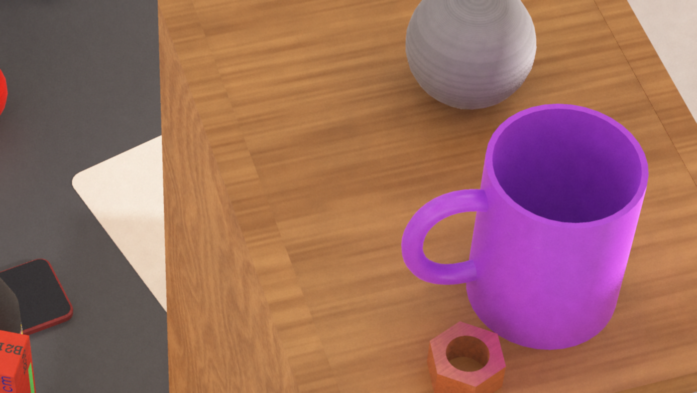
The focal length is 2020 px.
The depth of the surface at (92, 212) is 1801 mm.
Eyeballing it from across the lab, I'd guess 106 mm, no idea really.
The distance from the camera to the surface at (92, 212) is 1801 mm.
